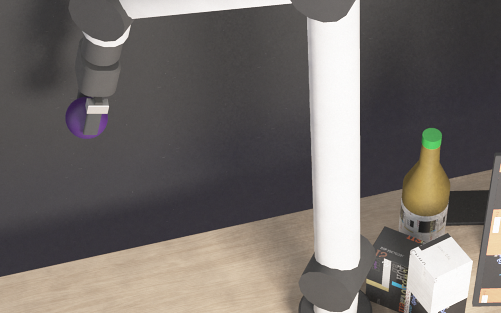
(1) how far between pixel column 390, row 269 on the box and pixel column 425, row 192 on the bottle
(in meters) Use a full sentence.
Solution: The distance from pixel column 390, row 269 on the box to pixel column 425, row 192 on the bottle is 0.14 meters.
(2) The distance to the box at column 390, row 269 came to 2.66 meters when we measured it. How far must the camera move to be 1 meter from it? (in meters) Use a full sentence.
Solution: That would be 1.66 meters.
